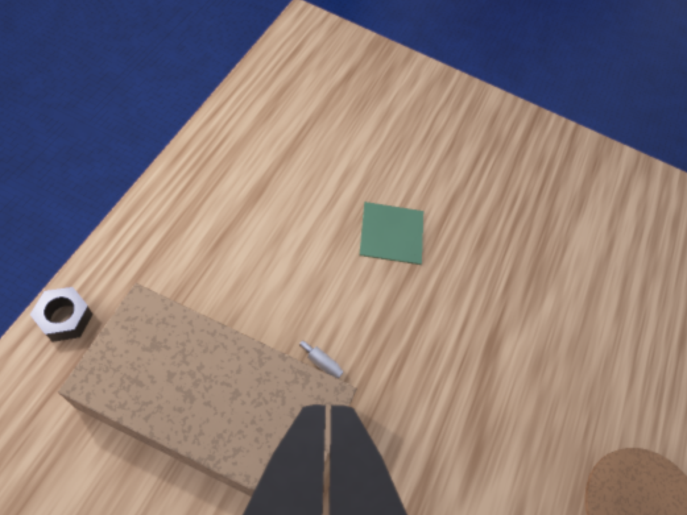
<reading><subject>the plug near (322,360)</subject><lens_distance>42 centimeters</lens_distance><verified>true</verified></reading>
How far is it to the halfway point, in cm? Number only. 21
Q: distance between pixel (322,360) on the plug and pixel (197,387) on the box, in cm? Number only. 9.3
